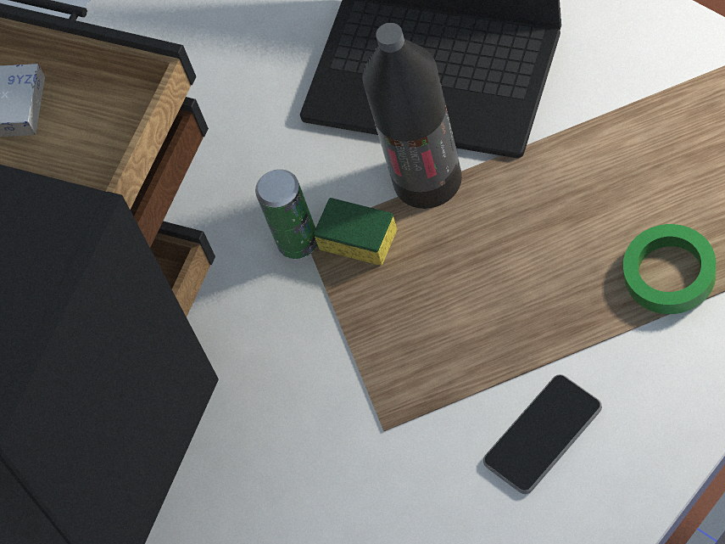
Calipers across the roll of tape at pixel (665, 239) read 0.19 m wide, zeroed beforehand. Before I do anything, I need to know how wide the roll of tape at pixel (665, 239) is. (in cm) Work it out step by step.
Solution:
Physical span = 19.0 cm (your figure)
There's nothing to calculate: the width is 19.0 cm.
